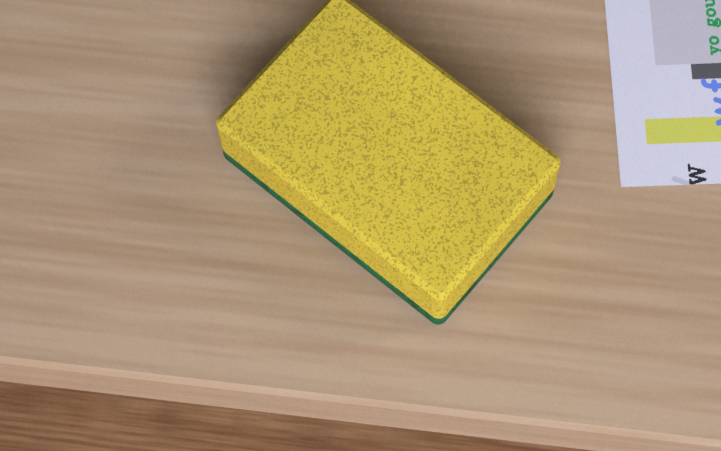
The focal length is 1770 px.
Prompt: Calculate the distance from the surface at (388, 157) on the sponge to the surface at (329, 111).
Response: 2.5cm

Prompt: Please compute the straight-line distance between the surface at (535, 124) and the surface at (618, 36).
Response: 4.5cm

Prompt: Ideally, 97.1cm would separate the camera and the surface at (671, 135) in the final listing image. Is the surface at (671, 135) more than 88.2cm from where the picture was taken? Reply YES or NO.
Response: NO

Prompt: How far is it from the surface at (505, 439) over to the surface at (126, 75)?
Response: 18.2cm

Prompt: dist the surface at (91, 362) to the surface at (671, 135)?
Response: 21.1cm

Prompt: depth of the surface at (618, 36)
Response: 62.1cm

